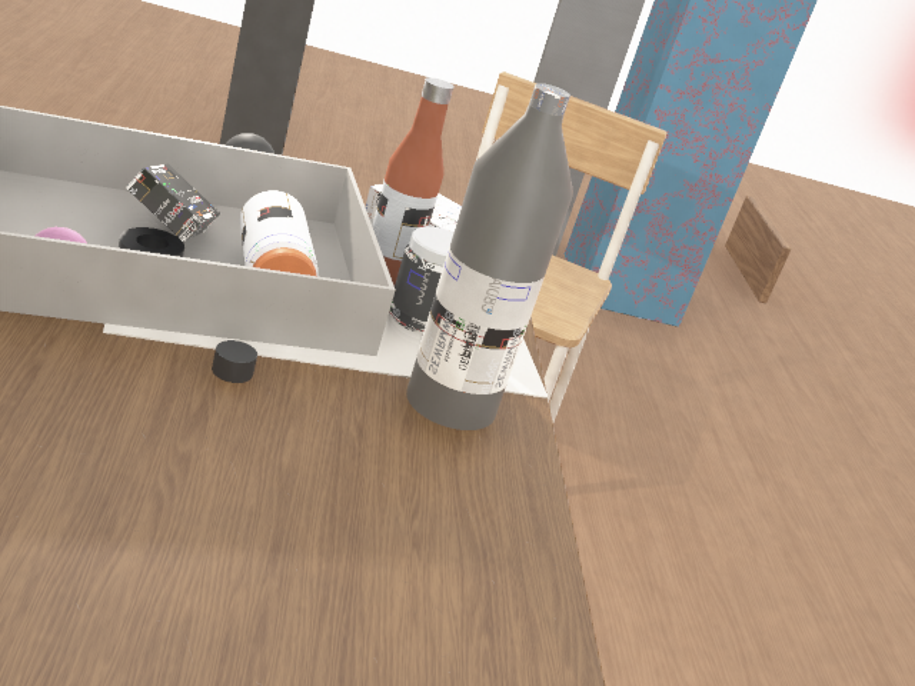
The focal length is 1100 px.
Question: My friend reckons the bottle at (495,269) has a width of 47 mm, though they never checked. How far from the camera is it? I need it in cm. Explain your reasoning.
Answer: Physical size ≈ 8.5 cm
Endpoints: (452, 240), (545, 271)
Size in the image = sqrt((545 - 452)^2 + (271 - 240)^2) = 98 px
Distance from the camera = focal length * physical size / size in the image = 1100 * 8.5 / 98 = 95.4 cm
